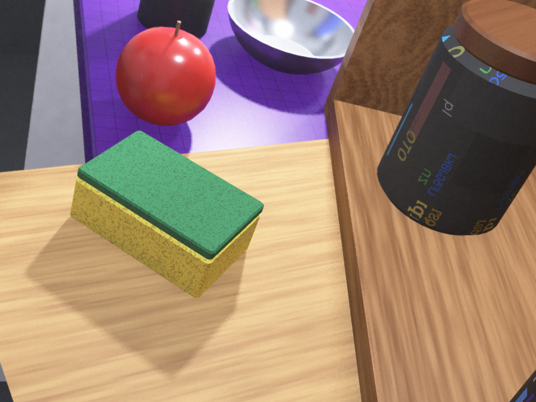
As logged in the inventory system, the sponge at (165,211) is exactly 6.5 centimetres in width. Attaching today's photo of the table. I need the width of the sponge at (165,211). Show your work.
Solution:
Actual size = 6.5 cm (as stated)
So the width is 6.5 cm.
